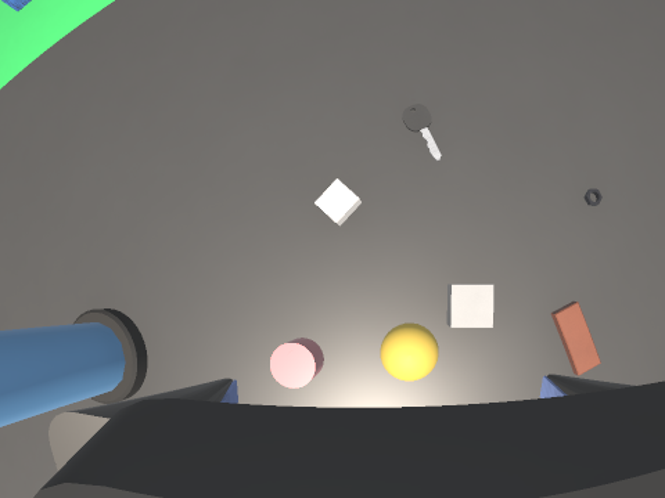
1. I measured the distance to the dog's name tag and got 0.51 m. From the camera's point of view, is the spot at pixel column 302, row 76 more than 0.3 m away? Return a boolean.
true
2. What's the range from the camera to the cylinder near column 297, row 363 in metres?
0.308 m
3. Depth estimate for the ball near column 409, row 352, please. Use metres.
0.286 m
